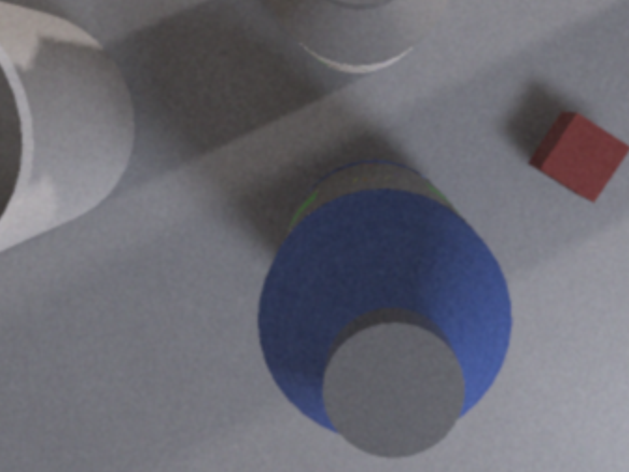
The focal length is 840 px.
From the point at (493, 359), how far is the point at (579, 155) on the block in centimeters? The distance is about 12.7 cm.
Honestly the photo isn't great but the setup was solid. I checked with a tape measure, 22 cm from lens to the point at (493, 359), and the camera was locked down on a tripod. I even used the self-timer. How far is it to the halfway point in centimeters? It works out to 11 cm.
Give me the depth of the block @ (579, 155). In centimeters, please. Depth: 31.5 cm.
